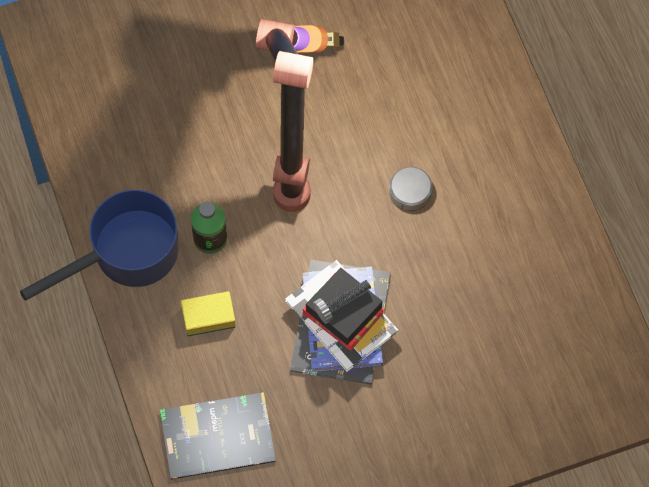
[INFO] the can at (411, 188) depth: 4.25 metres.
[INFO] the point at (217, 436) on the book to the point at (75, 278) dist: 1.19 metres.
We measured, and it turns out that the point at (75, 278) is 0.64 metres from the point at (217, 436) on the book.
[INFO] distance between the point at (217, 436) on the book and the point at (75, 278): 0.64 metres.
